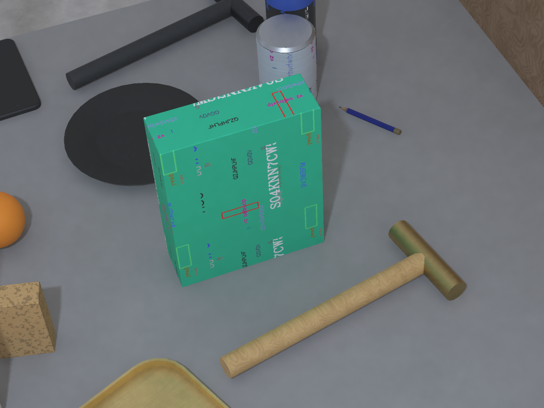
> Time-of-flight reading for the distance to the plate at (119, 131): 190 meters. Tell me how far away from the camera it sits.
I think there's been a mix-up: it looks like 1.49 meters, not 190 meters.
